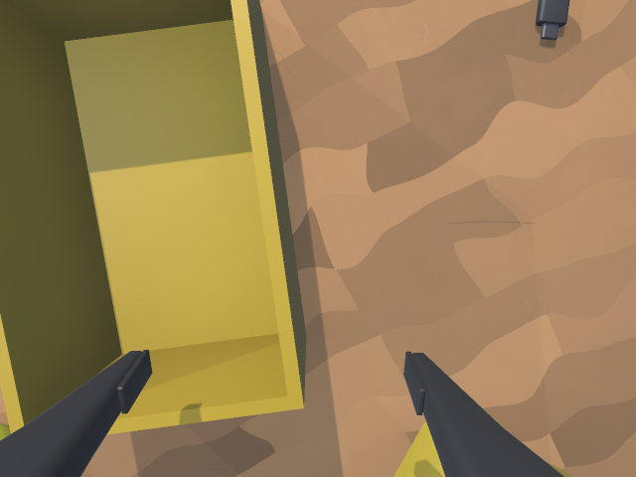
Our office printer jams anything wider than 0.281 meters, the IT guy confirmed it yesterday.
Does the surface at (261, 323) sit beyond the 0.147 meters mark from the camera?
yes

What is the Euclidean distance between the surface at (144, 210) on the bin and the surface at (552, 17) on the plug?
0.228 meters

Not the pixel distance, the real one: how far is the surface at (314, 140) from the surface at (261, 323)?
0.101 meters

